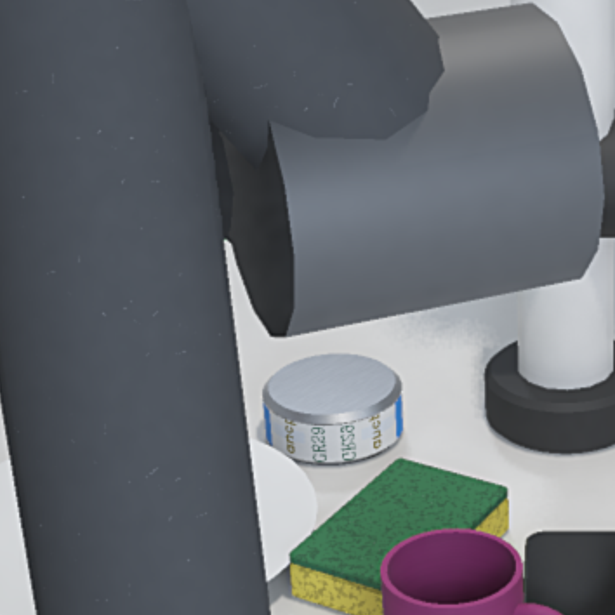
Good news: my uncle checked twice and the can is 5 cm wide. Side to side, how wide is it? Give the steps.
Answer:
Actual size ≈ 5.0 cm (given)
So the width is 5.0 cm.
